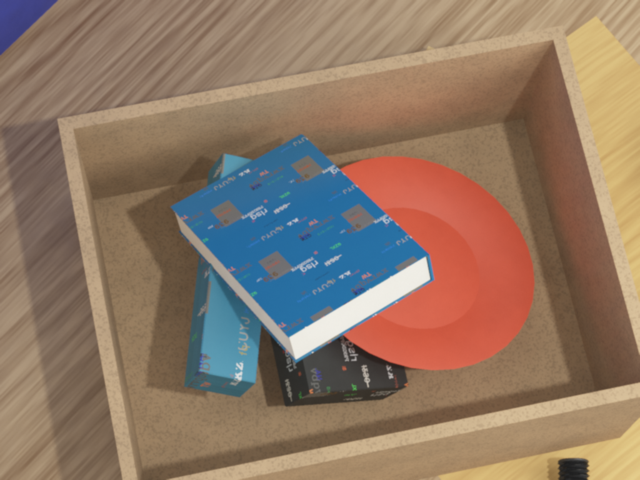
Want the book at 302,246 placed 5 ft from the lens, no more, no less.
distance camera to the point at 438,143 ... 5 ft.
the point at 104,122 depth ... 4 ft.
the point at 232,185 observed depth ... 5 ft.
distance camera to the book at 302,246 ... 4 ft.
